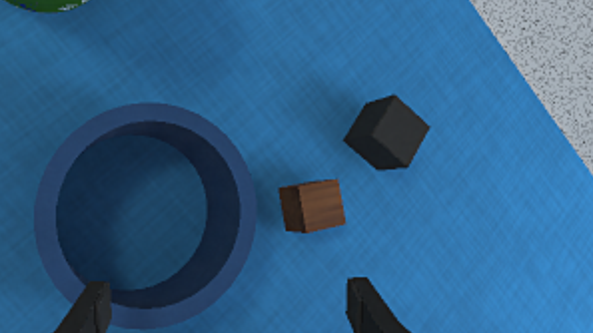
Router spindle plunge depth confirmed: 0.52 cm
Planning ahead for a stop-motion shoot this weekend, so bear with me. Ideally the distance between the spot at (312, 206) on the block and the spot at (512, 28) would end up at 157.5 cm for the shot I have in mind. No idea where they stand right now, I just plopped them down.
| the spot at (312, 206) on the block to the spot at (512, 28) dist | 124 cm |
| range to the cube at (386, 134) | 28.7 cm |
